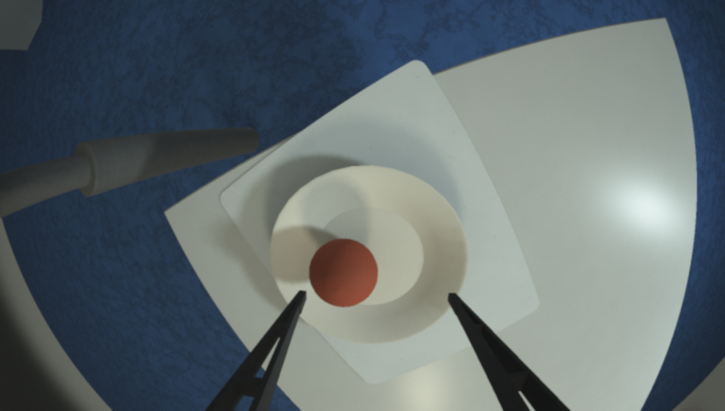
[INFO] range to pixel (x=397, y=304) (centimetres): 30.6
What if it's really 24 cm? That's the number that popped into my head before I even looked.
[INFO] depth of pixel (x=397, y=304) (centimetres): 30.6
